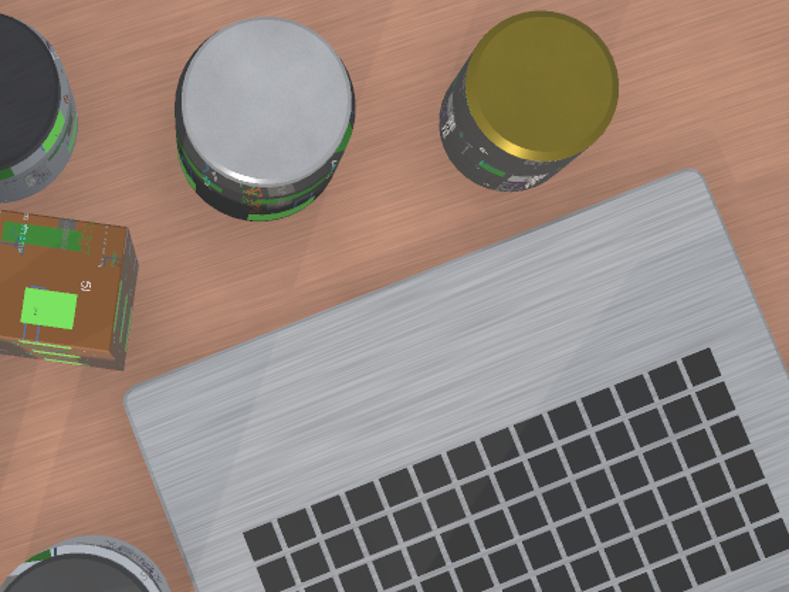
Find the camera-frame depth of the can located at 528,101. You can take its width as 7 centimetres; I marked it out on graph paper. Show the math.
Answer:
Real size ≈ 7.0 cm (given)
Opposite edges: (474, 49), (579, 154)
Size in pixels = √((579 − 474)² + (154 − 49)²) = 148 px
Focal length ≈ 1900 px
Depth = focal length × real size / size in pixels = 1900 × 7.0 / 148 = 89.9 cm
